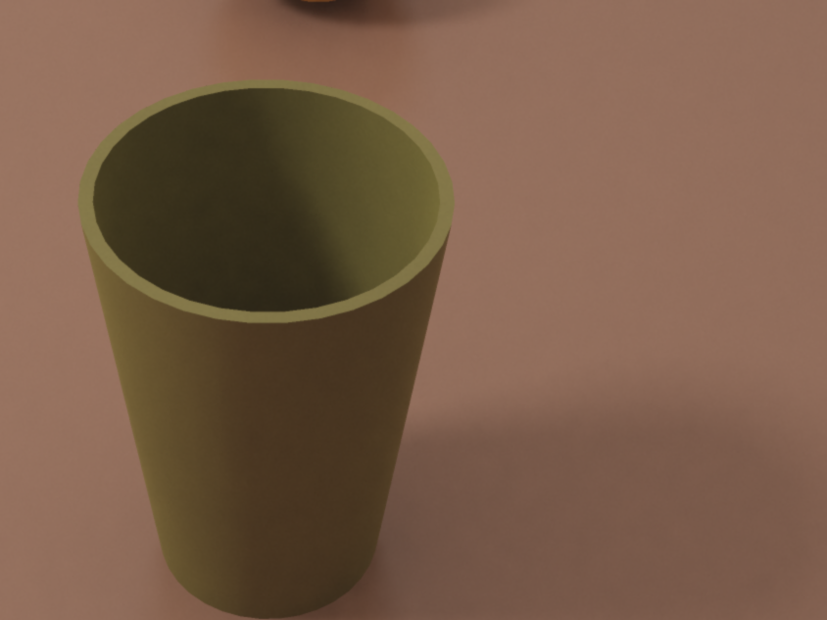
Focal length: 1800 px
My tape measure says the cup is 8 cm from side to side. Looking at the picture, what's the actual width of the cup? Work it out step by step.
Real size = 8.0 cm, as given
Answer: 8.0 cm
